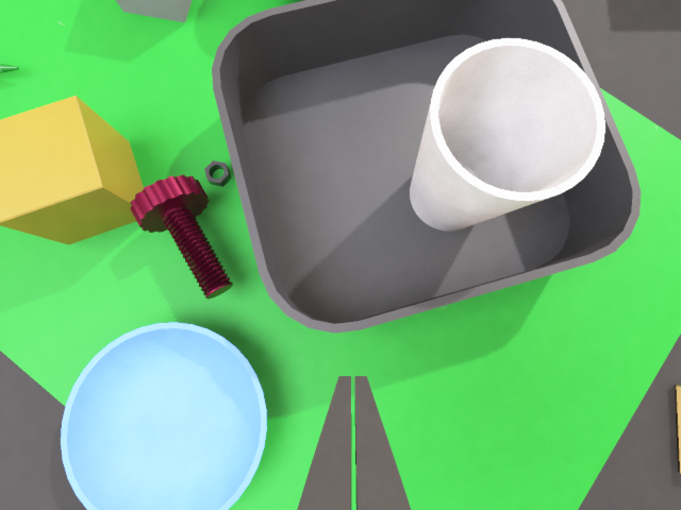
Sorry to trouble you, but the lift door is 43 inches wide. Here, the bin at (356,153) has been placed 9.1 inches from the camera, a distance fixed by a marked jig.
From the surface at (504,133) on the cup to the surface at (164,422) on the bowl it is 9.1 inches.
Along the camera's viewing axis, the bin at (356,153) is 9.1 inches out.
